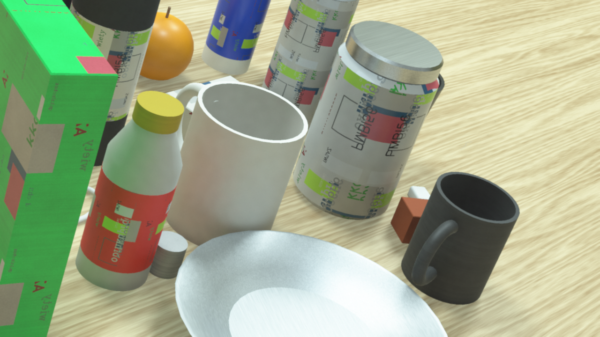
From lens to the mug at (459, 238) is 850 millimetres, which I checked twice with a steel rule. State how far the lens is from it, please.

850 millimetres

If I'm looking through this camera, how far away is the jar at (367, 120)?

881 millimetres

